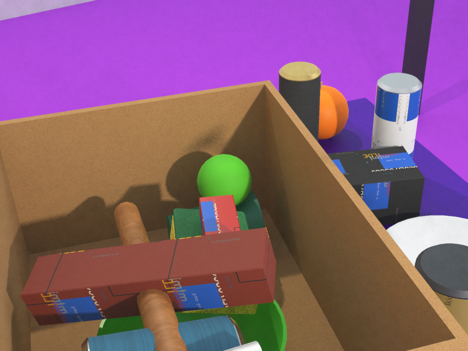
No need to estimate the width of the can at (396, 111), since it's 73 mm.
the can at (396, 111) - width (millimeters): 73
